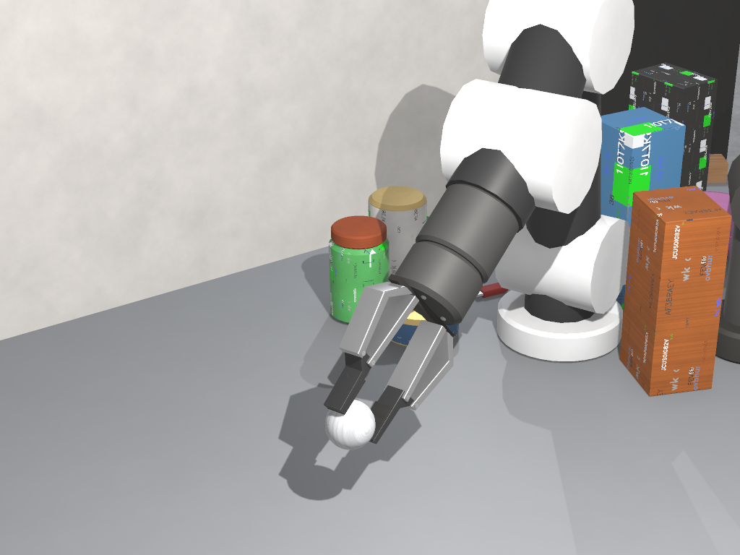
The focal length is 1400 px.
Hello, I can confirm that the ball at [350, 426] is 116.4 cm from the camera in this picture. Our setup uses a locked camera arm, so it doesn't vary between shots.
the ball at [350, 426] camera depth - 116.4 cm
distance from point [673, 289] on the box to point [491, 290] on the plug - 29.5 cm
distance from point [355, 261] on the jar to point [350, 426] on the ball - 37.9 cm
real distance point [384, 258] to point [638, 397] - 31.4 cm
